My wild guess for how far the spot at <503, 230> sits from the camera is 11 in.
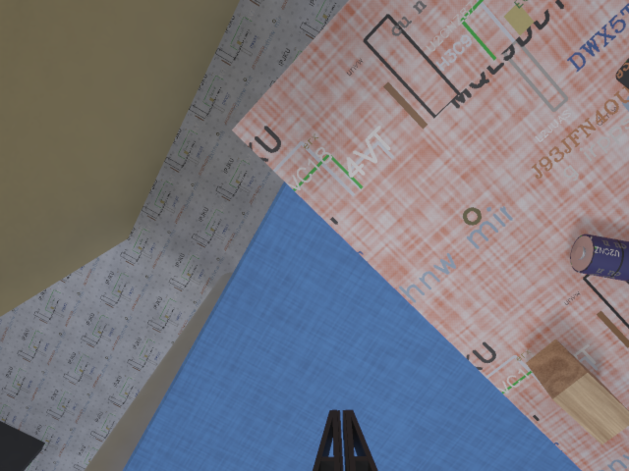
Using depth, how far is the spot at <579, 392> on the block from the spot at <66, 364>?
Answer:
57.7 in
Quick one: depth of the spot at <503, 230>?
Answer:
9.6 in
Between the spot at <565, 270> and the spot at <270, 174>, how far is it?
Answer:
37.9 in
